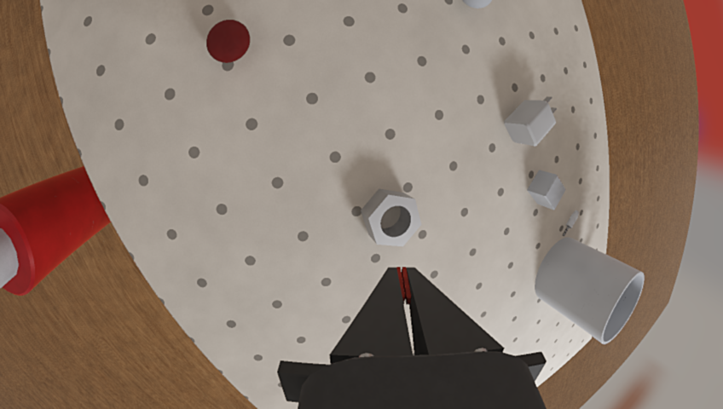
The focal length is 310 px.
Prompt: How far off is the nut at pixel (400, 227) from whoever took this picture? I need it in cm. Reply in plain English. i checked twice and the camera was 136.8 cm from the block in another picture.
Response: That's 24.2 cm.

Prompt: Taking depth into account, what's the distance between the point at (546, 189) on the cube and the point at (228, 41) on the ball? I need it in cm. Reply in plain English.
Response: approx 29.6 cm

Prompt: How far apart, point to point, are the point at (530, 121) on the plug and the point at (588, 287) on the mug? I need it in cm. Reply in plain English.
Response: Around 19.2 cm.

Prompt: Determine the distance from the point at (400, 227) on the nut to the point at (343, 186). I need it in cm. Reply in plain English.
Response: approx 5.6 cm

